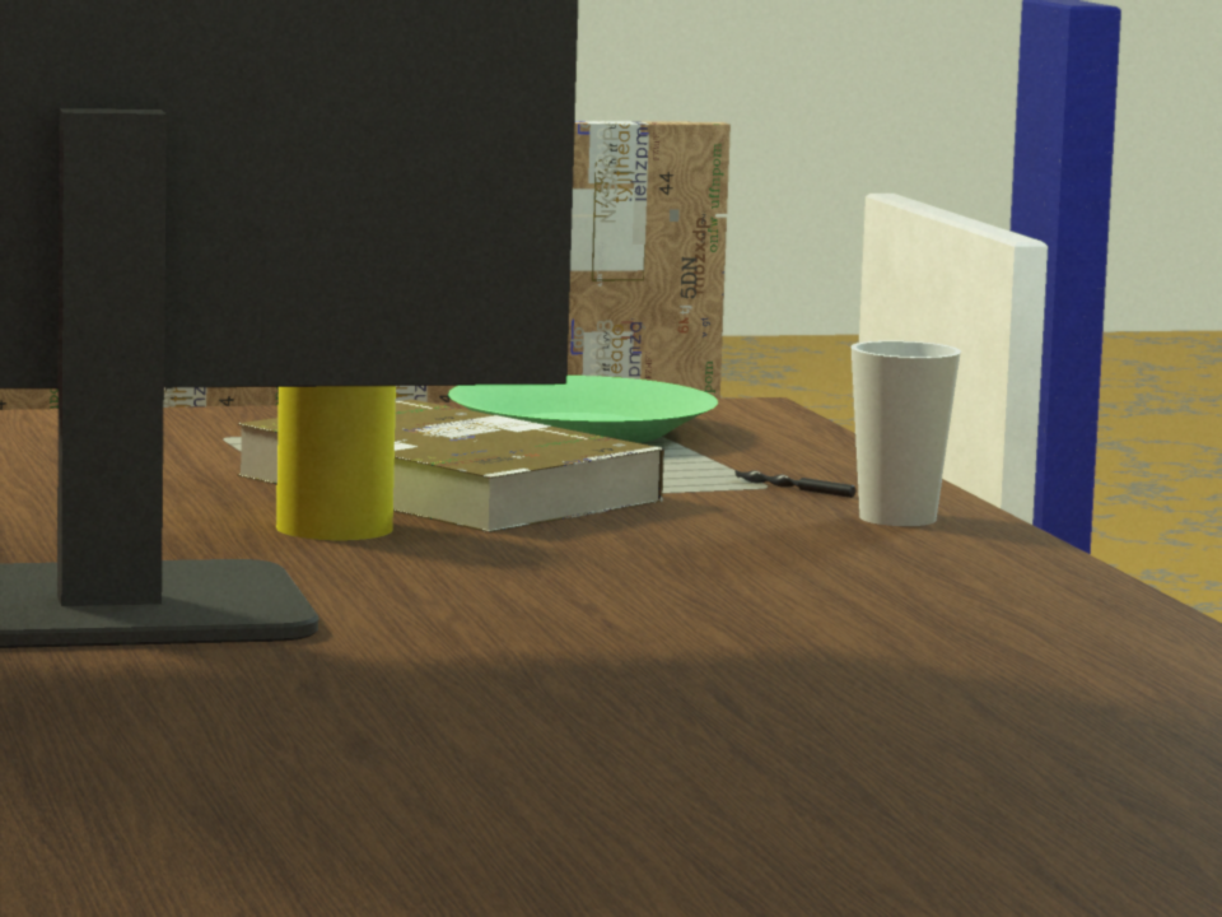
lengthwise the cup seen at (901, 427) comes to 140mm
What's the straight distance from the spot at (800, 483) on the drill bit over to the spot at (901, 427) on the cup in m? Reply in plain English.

A string stretched from the spot at (800, 483) on the drill bit to the spot at (901, 427) on the cup would measure 0.16 m.

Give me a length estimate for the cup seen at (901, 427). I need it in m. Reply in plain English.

The longest visible dimension of the cup seen at (901, 427) is 0.14 m.

